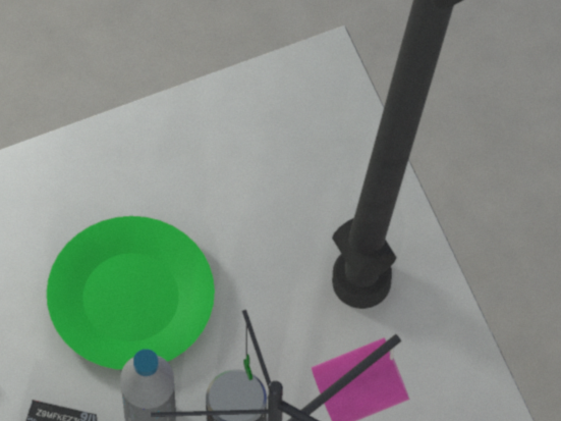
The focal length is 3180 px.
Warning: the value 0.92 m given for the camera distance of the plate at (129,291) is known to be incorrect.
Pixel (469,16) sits 5.1 m from the camera.
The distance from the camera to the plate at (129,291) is 4 m.
